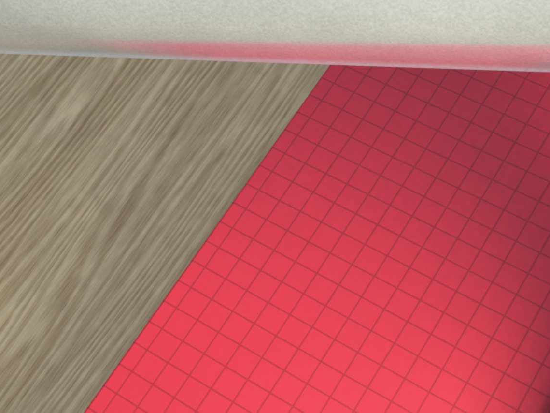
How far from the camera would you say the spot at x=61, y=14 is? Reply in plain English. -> Depth: 224 mm.
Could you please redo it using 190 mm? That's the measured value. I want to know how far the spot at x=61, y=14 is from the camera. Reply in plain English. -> The camera is 190 mm from the spot at x=61, y=14.
